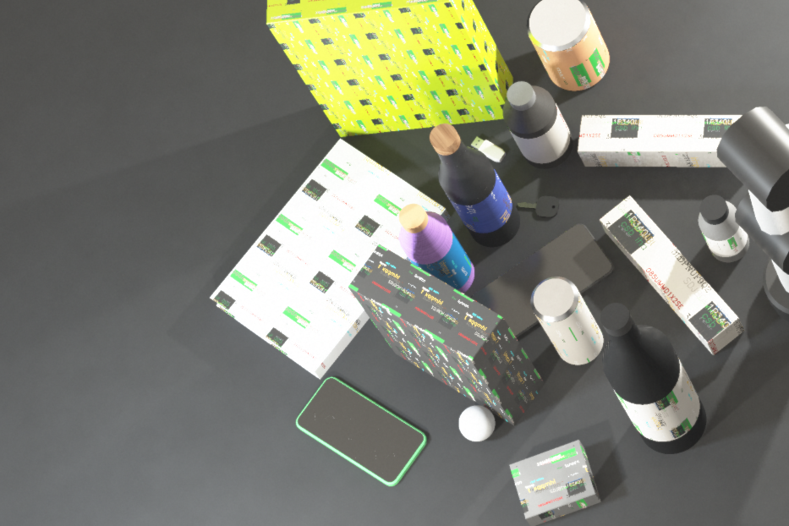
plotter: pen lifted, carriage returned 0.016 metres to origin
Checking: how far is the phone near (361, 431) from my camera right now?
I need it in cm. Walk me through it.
Physical size ~ 7.1 cm
Edge pixels: (344, 457), (378, 404)
Size in pixels = sqrt((378 - 344)**2 + (457 - 404)**2) = 63 px
Focal length ~ 3310 px
Distance from the camera = focal length * physical size / size in pixels = 3310 * 7.1 / 63 = 373.0 cm
